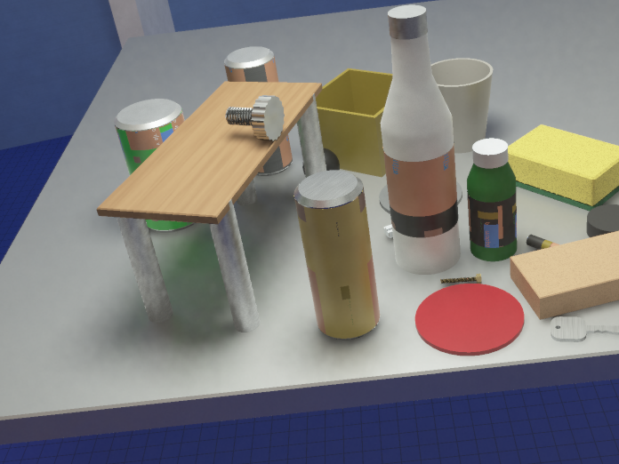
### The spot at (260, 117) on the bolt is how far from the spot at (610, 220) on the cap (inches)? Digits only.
12.9

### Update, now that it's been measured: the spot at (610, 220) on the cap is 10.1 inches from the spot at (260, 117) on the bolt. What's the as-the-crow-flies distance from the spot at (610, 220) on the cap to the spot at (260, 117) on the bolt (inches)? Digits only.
10.1

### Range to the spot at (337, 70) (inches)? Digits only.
36.5

